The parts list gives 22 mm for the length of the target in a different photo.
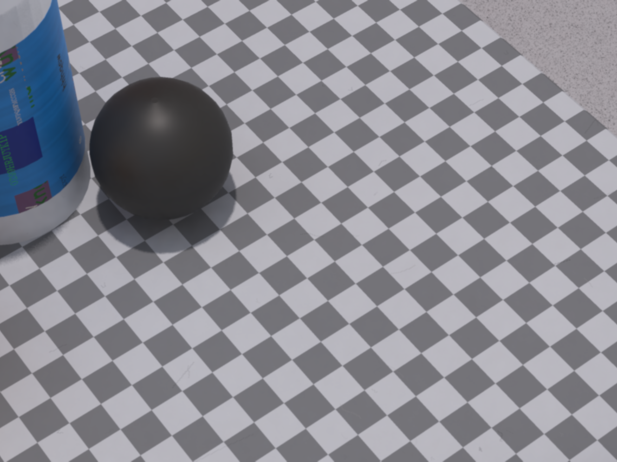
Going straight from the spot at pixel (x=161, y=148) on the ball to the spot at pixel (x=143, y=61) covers 90 mm.
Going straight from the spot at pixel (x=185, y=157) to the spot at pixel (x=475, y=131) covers 113 mm.
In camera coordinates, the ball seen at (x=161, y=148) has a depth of 491 mm.
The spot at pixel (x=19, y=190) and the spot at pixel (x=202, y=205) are 60 mm apart.
